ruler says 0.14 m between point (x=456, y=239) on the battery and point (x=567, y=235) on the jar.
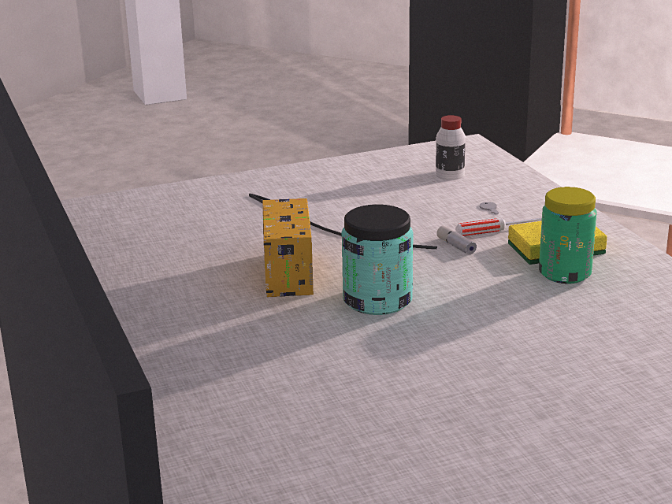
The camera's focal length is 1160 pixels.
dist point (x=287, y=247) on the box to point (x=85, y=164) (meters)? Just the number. 2.32
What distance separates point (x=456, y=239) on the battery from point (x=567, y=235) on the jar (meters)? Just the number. 0.14
